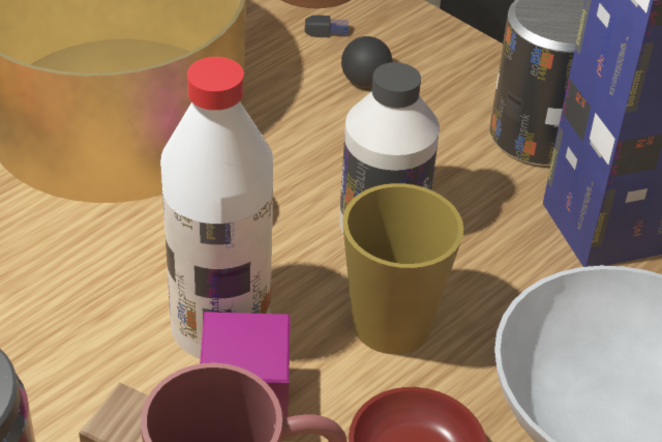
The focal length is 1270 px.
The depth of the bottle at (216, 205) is 0.693 m.
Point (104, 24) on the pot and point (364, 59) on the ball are 0.215 m apart.
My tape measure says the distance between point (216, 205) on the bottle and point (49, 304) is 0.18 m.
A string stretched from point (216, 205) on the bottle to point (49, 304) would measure 0.18 m.
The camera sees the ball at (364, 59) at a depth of 0.961 m.
